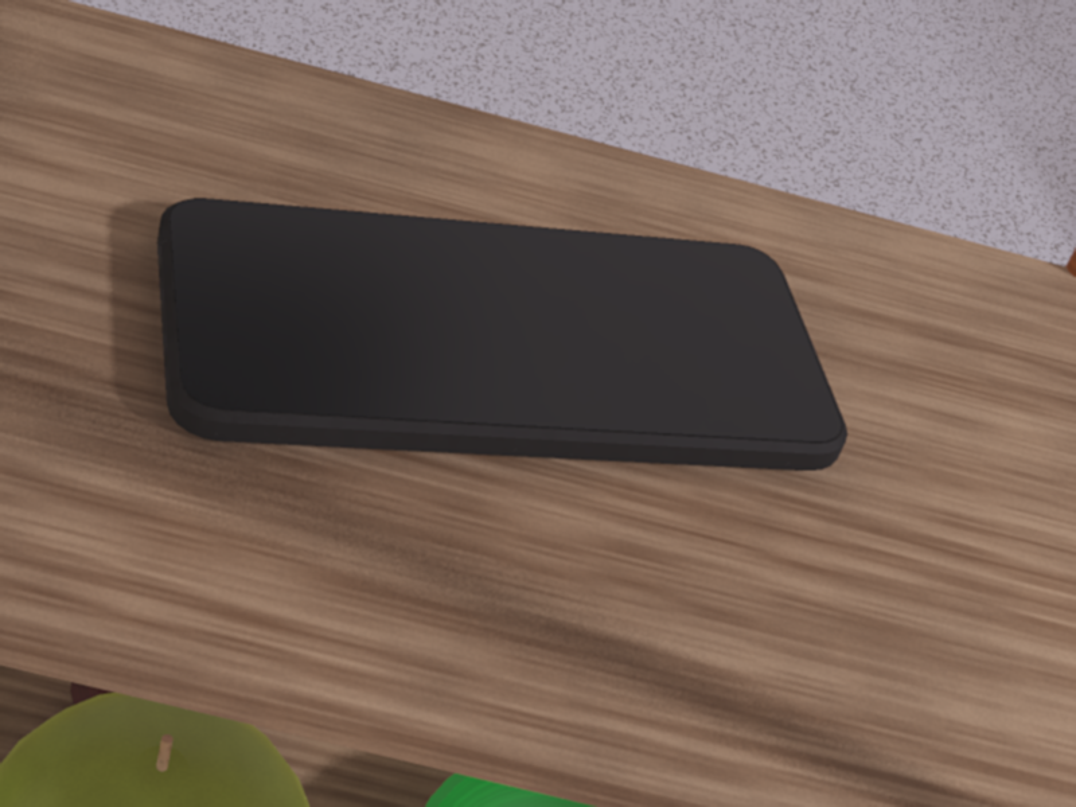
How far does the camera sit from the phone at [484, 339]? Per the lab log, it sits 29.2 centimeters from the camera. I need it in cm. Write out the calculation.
Depth = 29.2 cm (your figure)
Answer: 29.2 cm
